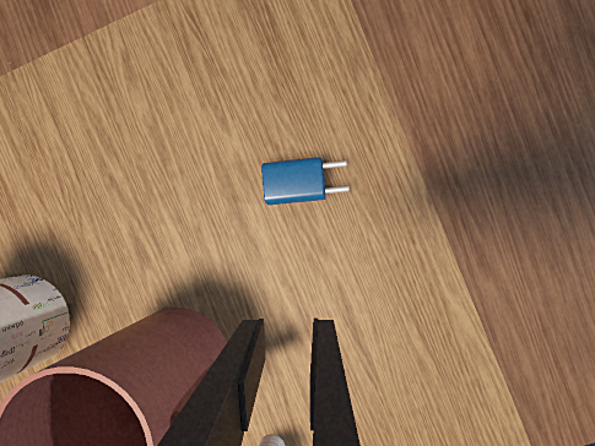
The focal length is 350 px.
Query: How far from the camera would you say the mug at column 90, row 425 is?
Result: ~25.7 cm
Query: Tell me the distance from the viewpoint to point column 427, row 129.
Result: ~26.1 cm
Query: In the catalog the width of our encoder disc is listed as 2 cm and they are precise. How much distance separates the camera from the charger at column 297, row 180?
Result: ~26.3 cm
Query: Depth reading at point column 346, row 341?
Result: ~27.7 cm
